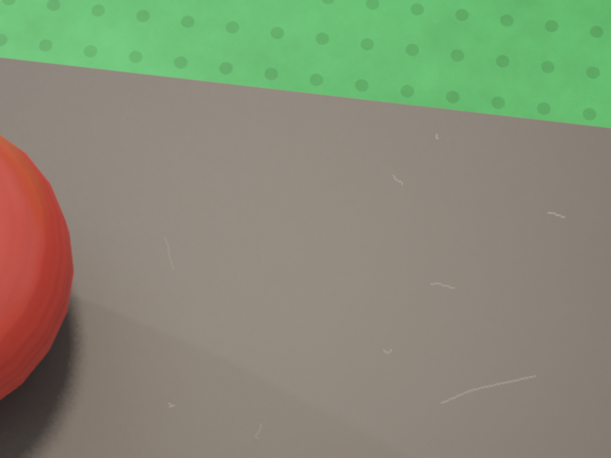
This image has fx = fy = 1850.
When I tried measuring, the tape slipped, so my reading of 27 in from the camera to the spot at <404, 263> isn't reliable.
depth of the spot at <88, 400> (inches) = 19.3
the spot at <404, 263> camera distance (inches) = 19.8
